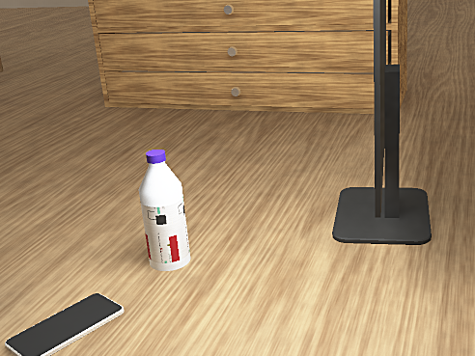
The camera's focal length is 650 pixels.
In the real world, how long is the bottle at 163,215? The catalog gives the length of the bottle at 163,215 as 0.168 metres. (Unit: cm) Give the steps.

True span ≈ 16.8 cm (your figure)
There's nothing to calculate: the length is 16.8 cm.
